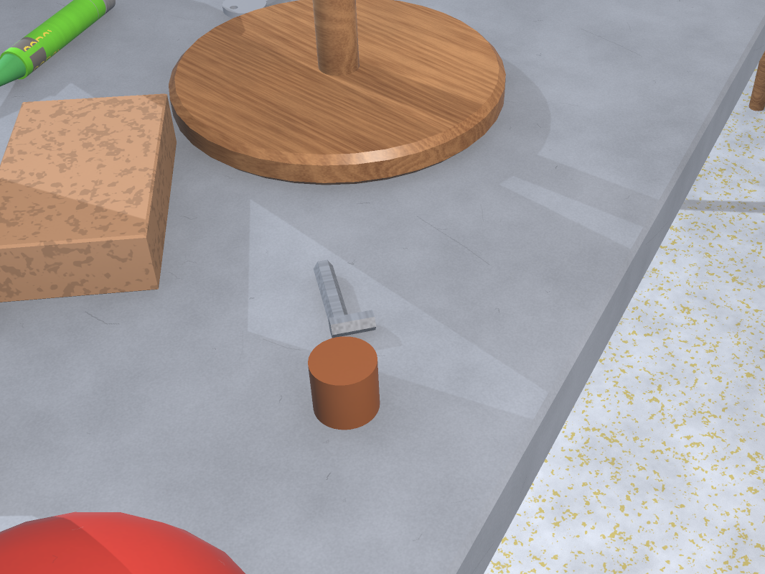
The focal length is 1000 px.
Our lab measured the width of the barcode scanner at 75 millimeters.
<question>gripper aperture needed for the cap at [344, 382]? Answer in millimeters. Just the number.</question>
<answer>19</answer>
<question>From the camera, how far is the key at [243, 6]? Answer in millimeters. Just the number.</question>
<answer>497</answer>
